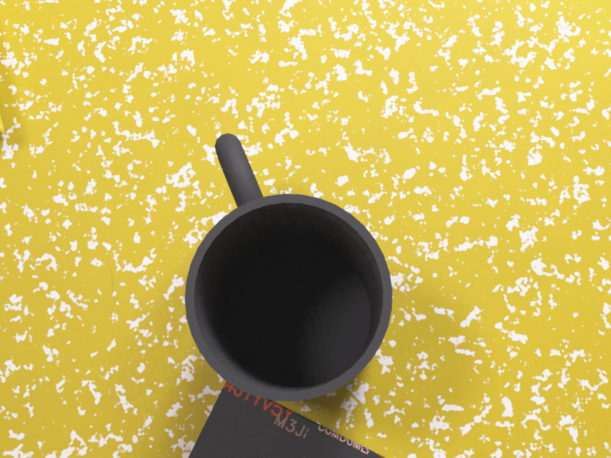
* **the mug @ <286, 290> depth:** 0.357 metres.
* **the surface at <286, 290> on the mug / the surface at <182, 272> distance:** 0.047 metres.
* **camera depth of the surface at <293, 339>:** 0.353 metres.
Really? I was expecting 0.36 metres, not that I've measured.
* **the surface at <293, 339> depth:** 0.353 metres.
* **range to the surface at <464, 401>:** 0.35 metres.
